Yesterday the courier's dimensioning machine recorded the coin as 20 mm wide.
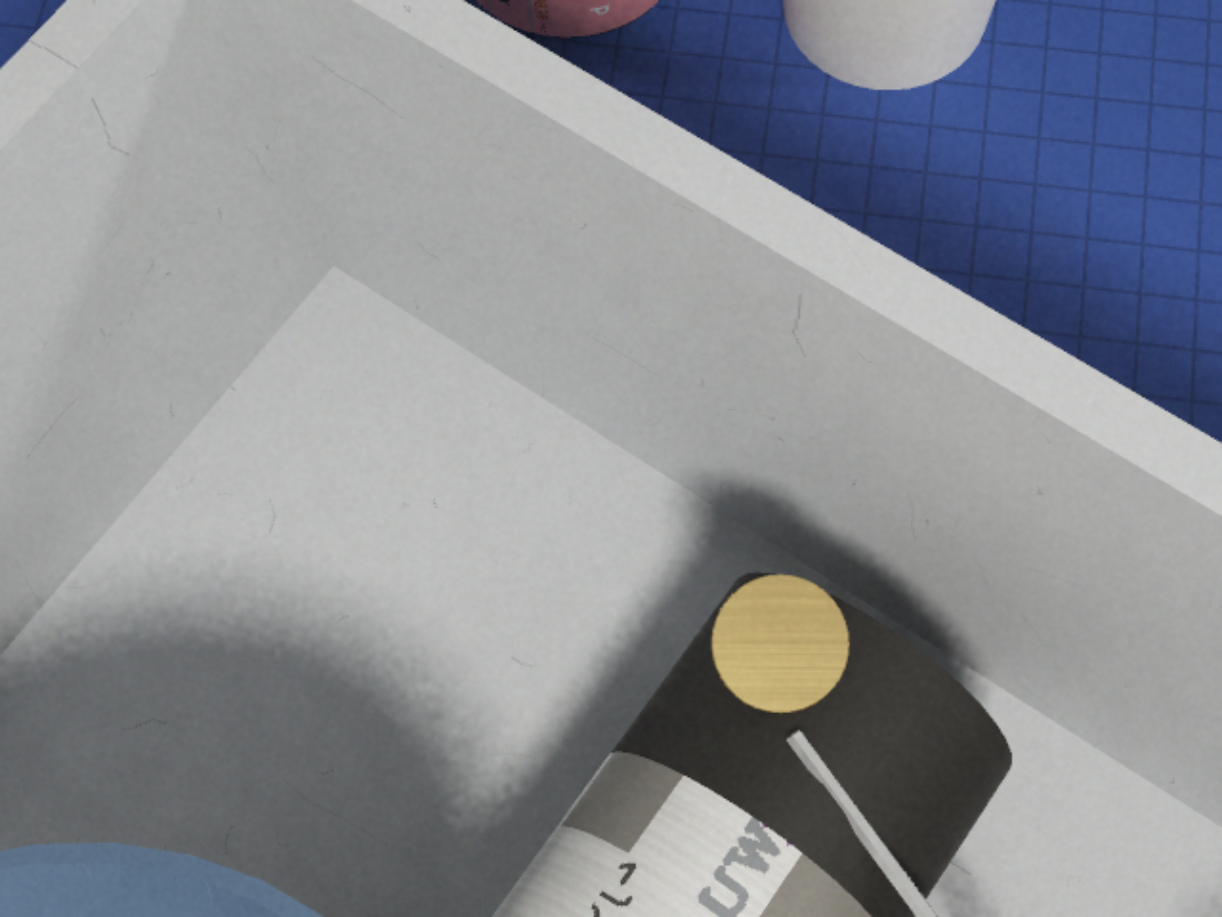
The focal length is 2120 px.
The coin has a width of 20 mm.
